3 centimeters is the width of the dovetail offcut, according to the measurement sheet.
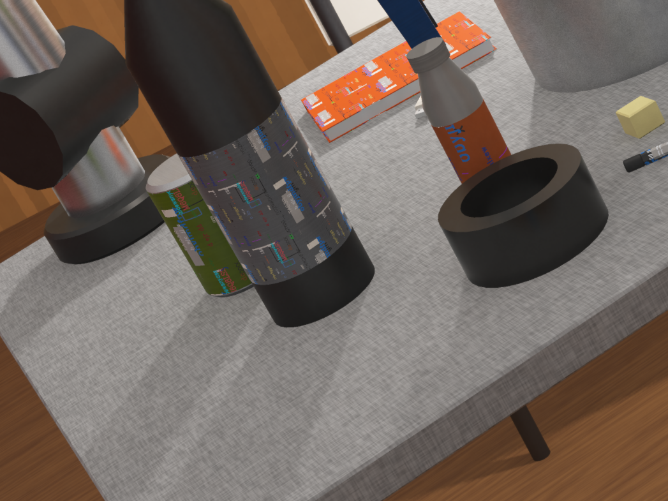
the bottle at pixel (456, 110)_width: 4 centimeters.
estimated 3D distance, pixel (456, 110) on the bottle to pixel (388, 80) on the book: 40 centimeters.
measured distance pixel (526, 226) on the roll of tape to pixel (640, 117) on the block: 18 centimeters.
